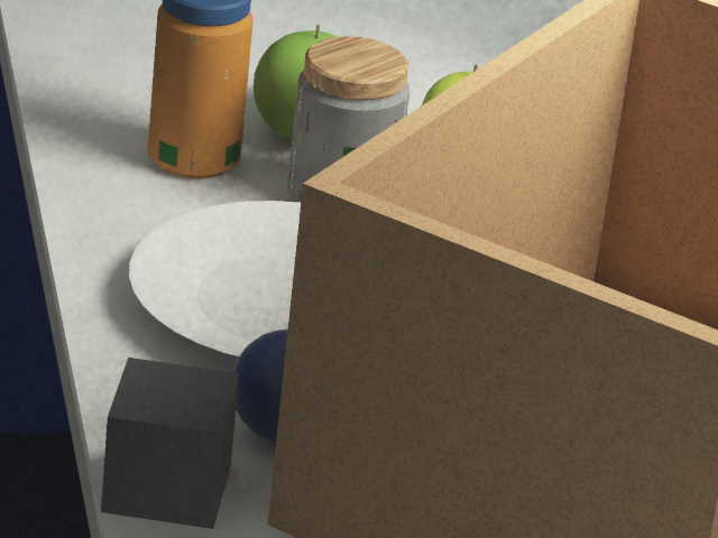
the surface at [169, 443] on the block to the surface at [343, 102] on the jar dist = 1.2 feet
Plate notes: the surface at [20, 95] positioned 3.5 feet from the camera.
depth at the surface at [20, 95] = 3.5 feet
